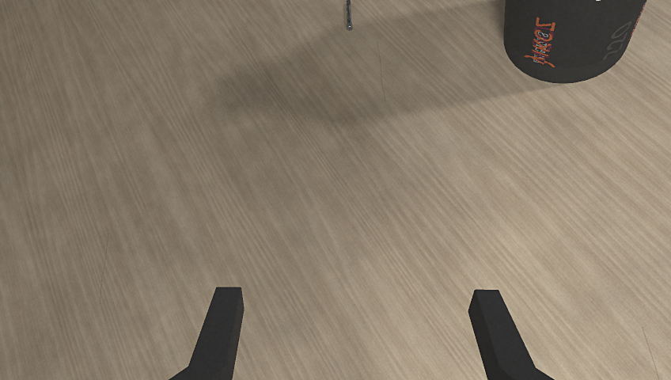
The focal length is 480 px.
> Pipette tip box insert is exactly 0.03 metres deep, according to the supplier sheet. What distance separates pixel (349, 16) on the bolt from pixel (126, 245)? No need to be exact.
0.21 metres.
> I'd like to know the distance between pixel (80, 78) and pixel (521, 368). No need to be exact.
0.39 metres.
